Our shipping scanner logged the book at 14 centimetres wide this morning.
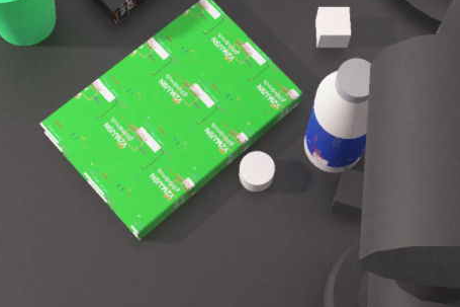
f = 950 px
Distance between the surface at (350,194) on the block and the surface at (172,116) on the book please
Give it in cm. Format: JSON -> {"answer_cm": 17.9}
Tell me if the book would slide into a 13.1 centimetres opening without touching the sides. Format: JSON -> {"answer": false}
